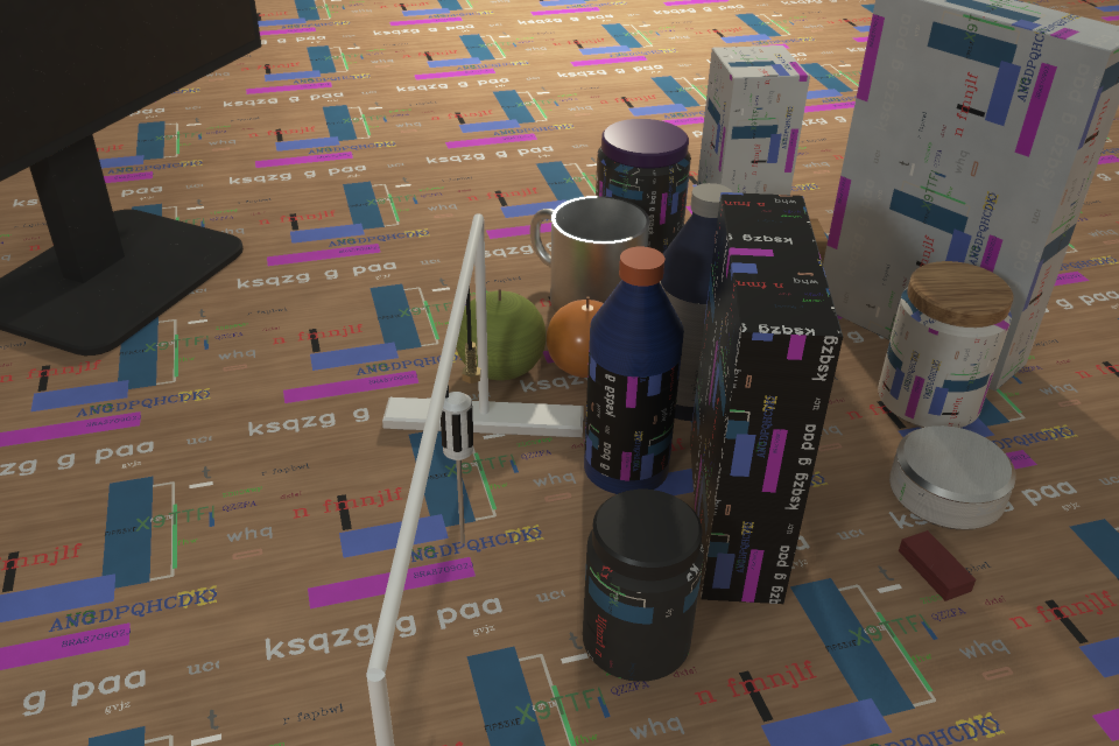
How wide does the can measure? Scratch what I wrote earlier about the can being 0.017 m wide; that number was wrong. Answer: 0.082 m
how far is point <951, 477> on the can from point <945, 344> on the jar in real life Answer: 0.107 m
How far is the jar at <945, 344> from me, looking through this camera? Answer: 0.804 m
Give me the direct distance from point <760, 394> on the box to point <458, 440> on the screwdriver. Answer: 0.177 m
